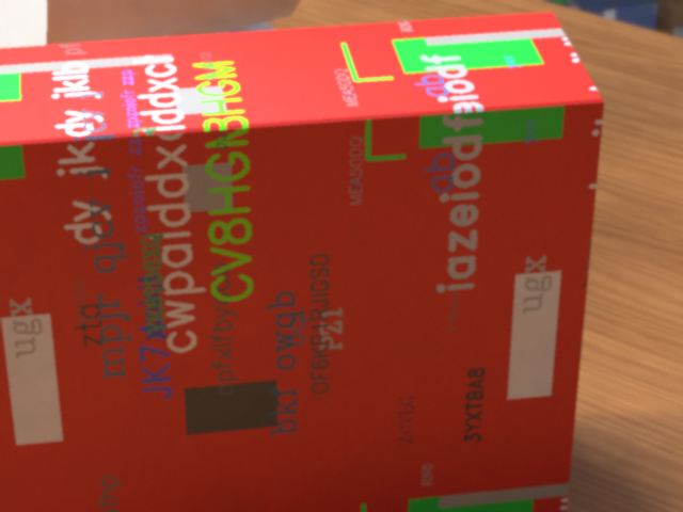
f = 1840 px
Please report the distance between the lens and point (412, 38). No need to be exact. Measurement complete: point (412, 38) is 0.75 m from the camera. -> 0.75 m
